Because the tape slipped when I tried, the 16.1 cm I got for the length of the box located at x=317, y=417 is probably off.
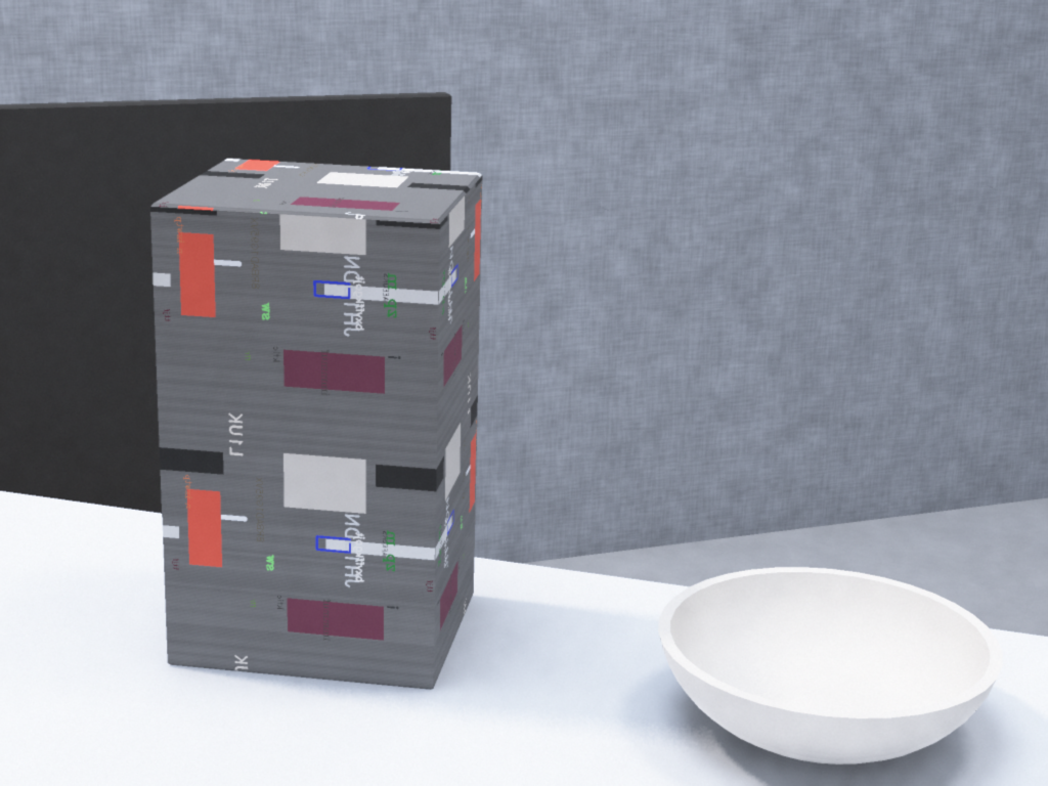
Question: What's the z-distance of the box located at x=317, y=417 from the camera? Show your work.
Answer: Real size: about 13.5 cm
Edge pixels: (306, 677), (317, 163)
Size in the image = sqrt((317 - 306)^2 + (677 - 163)^2) = 514 px
Focal length: about 1800 px
Distance = focal length * real size / size in the image = 1800 * 13.5 / 514 = 47.3 cm
